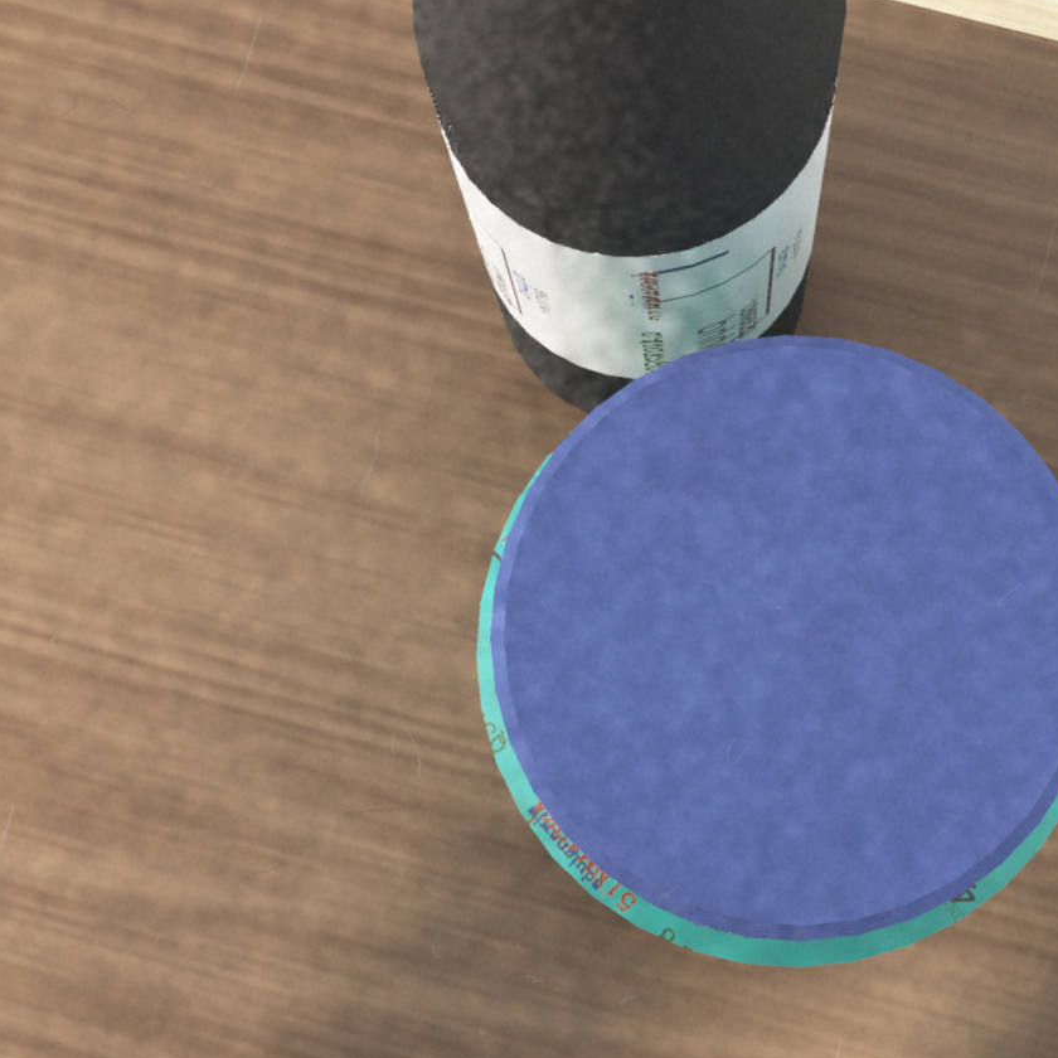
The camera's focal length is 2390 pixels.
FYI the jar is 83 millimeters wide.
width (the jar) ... 83 millimeters
